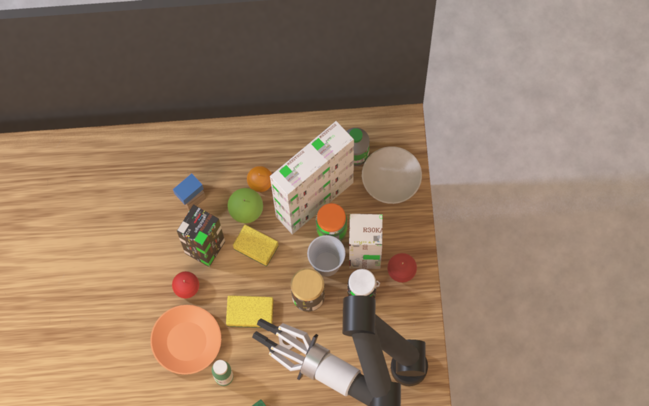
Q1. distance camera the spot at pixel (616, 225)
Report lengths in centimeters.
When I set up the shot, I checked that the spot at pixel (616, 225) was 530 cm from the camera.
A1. 530 cm

